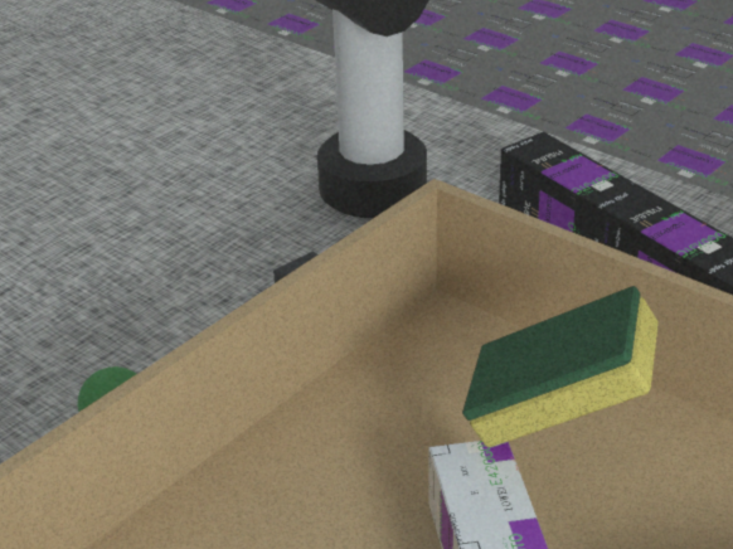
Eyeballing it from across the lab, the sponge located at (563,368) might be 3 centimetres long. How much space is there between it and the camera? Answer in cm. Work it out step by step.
True size ≈ 9.7 cm
Edges: (462, 409), (657, 332)
Size in pixels = √((657 − 462)² + (409 − 332)²) = 210 px
Focal length ≈ 1260 px
Distance = focal length × true size ÷ size in pixels = 1260 × 9.7 ÷ 210 = 58.2 cm
